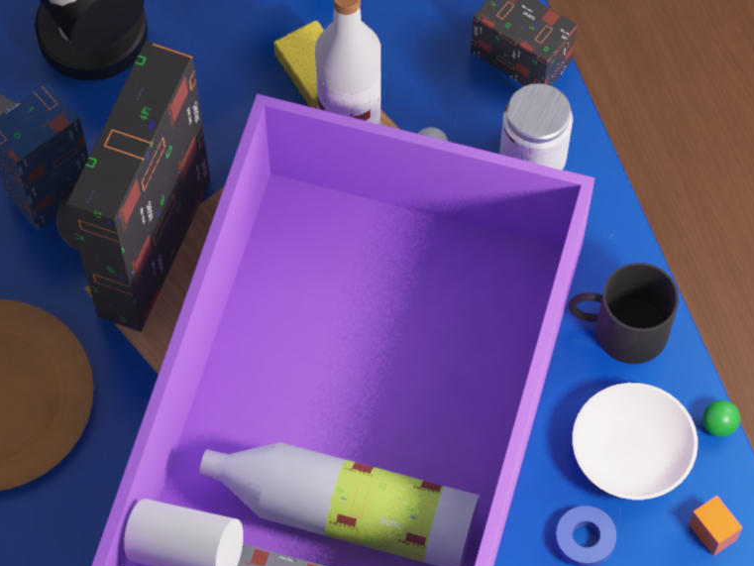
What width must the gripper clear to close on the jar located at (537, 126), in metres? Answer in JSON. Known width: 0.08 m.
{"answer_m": 0.08}
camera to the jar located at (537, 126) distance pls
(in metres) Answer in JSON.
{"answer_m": 2.67}
